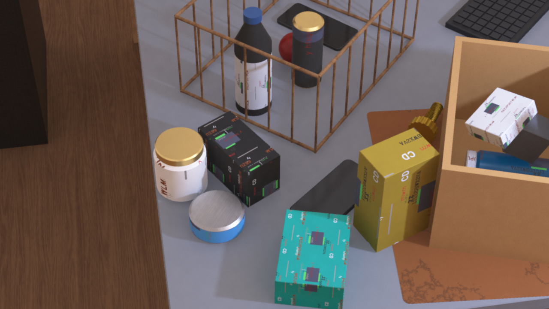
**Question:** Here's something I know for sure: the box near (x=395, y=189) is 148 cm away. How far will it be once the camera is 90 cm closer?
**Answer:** That comes to 58 cm.

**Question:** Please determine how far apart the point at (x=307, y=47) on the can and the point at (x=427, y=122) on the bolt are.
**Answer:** The distance from the point at (x=307, y=47) on the can to the point at (x=427, y=122) on the bolt is 23 cm.

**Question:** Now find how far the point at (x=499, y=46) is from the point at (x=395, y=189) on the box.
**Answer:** The direct distance between the point at (x=395, y=189) on the box and the point at (x=499, y=46) works out to 32 cm.

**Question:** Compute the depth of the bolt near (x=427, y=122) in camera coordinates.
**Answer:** Relative to the camera, the bolt near (x=427, y=122) sits at a depth of 169 cm.

